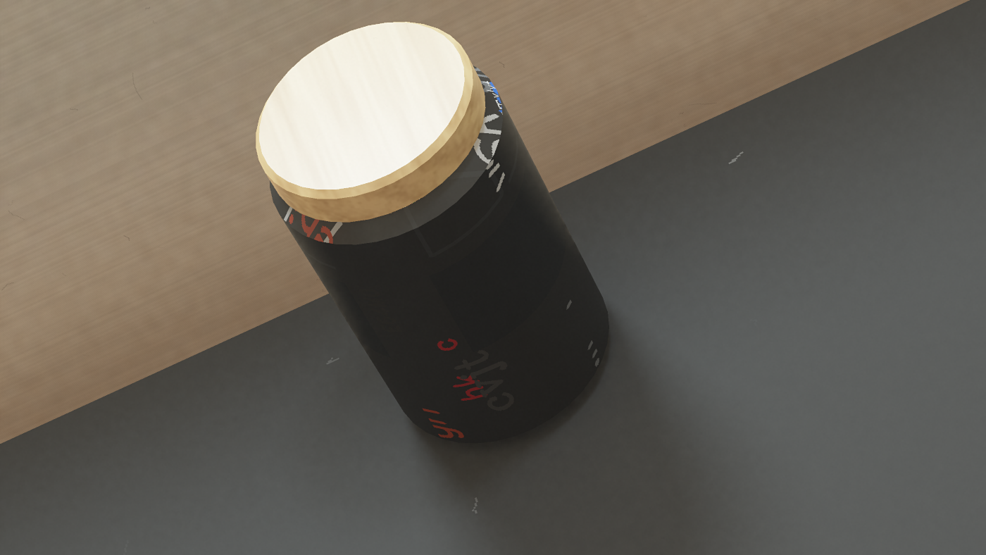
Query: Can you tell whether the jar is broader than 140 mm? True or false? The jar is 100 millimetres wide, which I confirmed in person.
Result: false
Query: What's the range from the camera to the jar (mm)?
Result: 1080 mm
